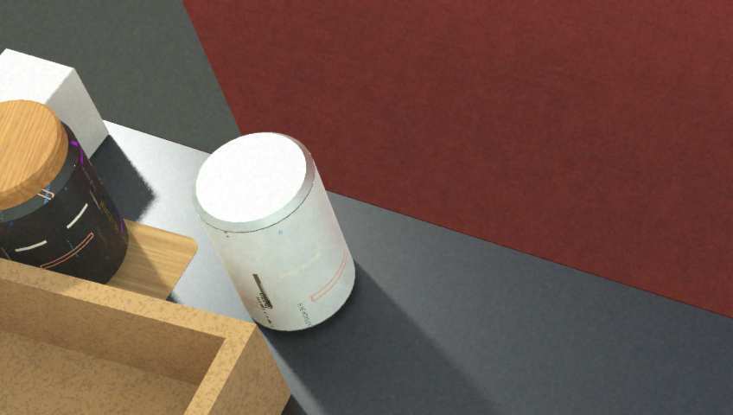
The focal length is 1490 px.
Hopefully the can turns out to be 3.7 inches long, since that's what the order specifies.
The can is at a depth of 33.1 inches.
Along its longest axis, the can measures 4.9 inches.
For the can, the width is 2.9 inches.
